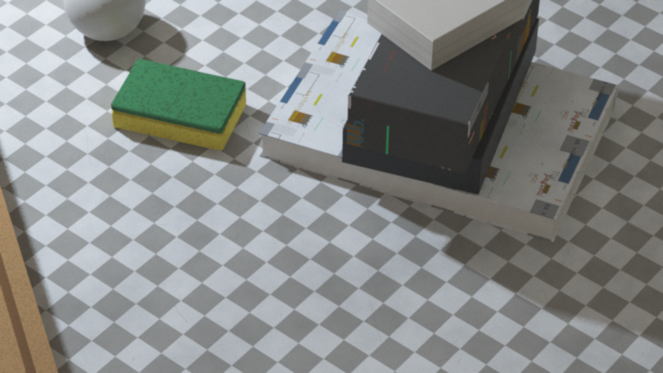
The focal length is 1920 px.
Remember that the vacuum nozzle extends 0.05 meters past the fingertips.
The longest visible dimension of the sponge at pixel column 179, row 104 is 0.1 meters.
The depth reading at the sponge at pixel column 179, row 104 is 1.48 meters.
